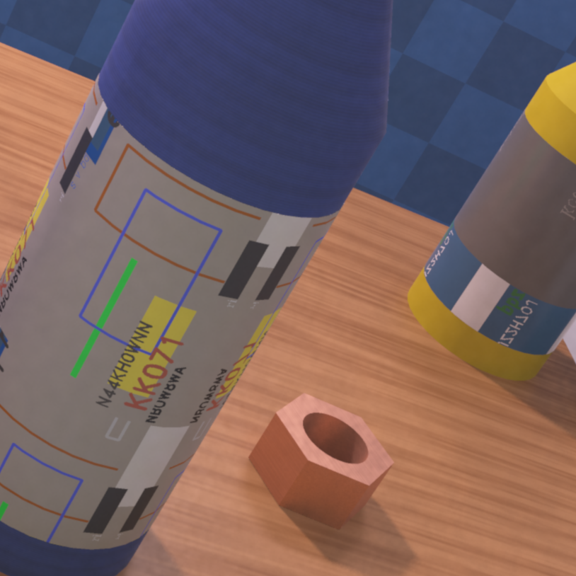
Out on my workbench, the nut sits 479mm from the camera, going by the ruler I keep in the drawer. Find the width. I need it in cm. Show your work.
Depth = 47.9 cm (as stated)
Endpoints: (268, 426), (370, 495)
Size in pixels = √((370 − 268)² + (495 − 426)²) = 123 px
Focal length ≈ 1430 px
Actual size = depth × size in pixels ÷ focal length = 47.9 × 123 ÷ 1430 = 4.1 cm
